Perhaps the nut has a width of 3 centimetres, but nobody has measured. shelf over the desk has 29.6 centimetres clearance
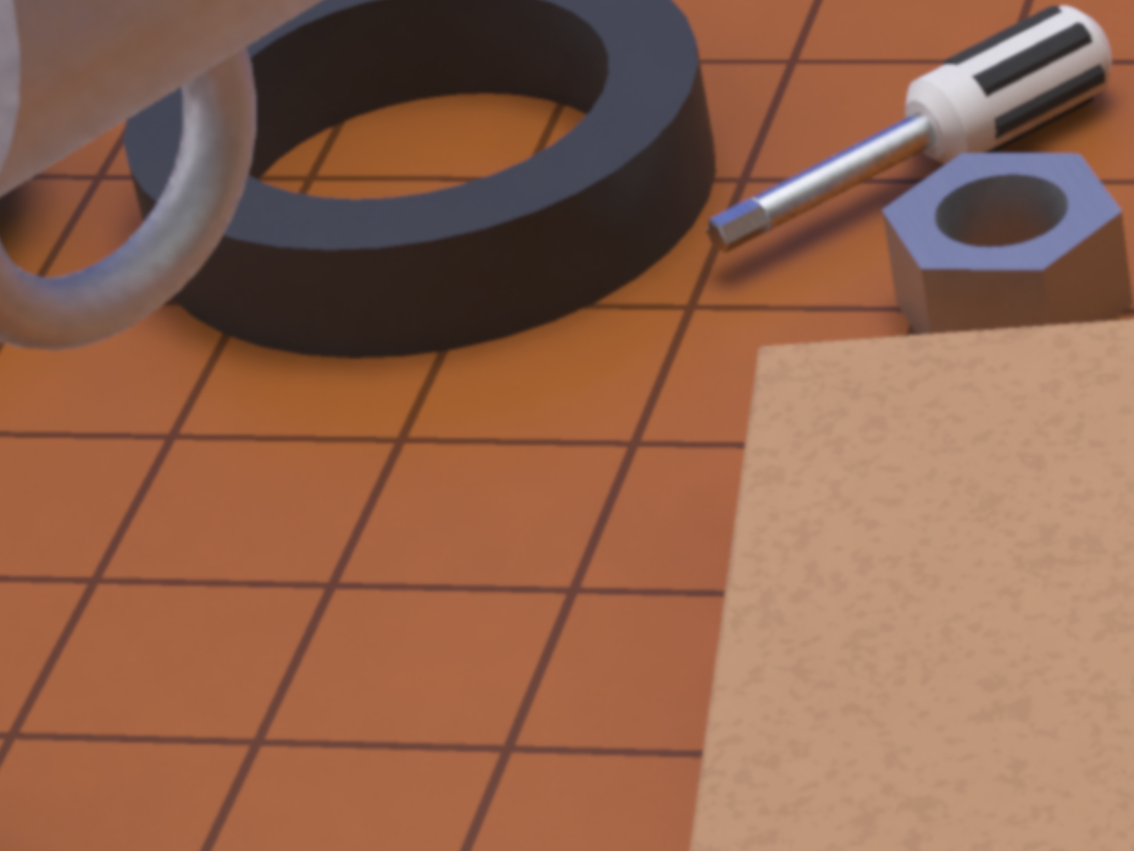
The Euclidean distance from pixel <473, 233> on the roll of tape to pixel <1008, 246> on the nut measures 9.9 centimetres.
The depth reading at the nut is 92.7 centimetres.
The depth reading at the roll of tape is 94.3 centimetres.
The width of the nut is 4.3 centimetres.
